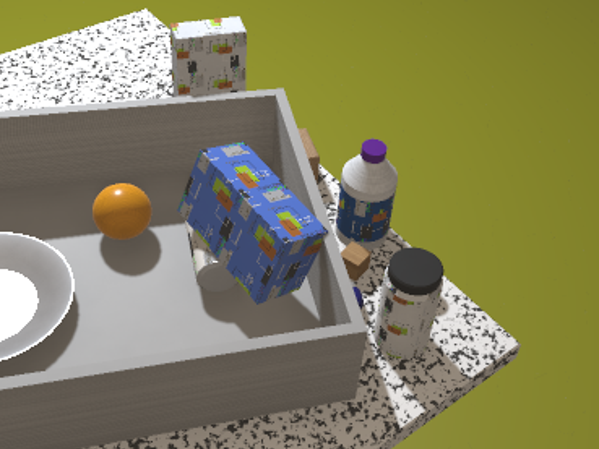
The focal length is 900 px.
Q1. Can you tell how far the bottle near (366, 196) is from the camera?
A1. 107.5 cm

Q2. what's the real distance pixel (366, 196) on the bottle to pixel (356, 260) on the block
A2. 7.8 cm

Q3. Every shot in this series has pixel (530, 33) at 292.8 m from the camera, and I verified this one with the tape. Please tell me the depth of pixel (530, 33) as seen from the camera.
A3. 292.8 m can't be right. It looks like about 292.8 cm.

